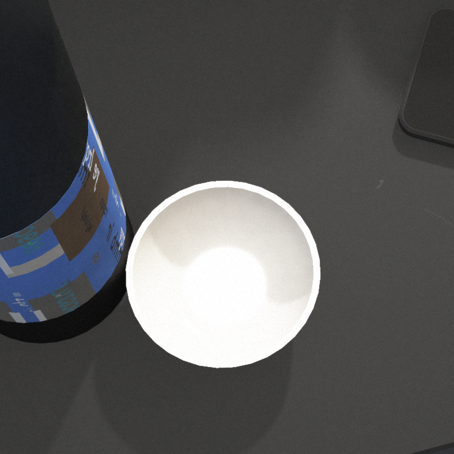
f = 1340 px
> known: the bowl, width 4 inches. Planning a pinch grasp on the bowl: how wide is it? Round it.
4 inches
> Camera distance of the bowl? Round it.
29 inches
